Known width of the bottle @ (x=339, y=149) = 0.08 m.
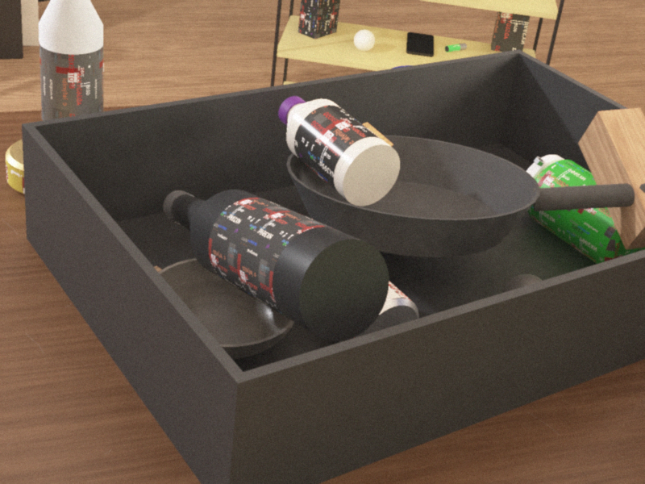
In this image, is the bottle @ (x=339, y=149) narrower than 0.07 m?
no
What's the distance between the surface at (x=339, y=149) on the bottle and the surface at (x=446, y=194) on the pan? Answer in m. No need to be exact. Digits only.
0.23
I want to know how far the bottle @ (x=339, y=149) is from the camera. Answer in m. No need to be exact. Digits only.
1.23
